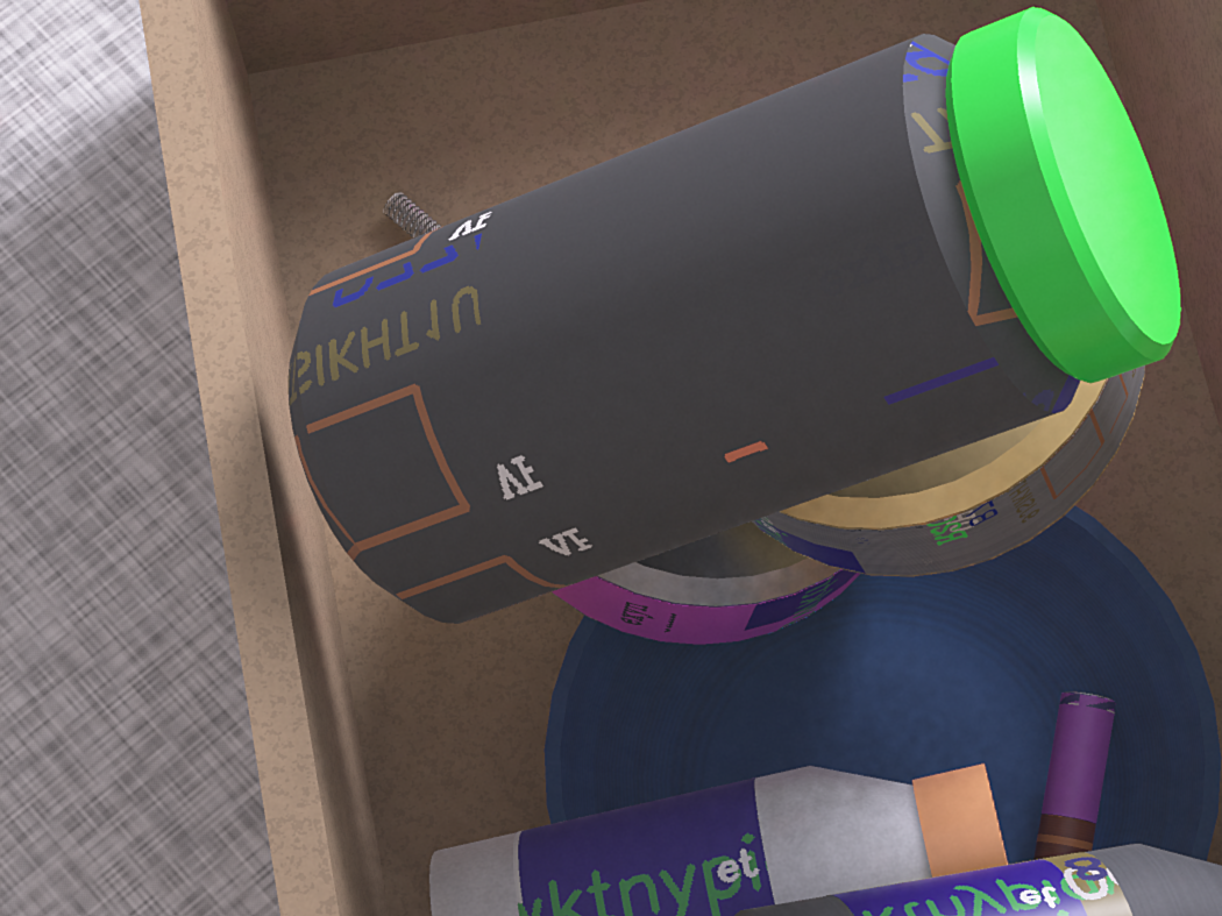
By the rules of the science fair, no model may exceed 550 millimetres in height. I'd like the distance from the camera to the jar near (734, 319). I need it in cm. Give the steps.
True size ≈ 14.4 cm
Edge pixels: (314, 494), (1146, 161)
Apparent size = √((1146 - 314)² + (494 - 161)²) = 896 px
Focal length ≈ 3410 px
Depth = focal length × true size / apparent size = 3410 × 14.4 / 896 = 54.8 cm
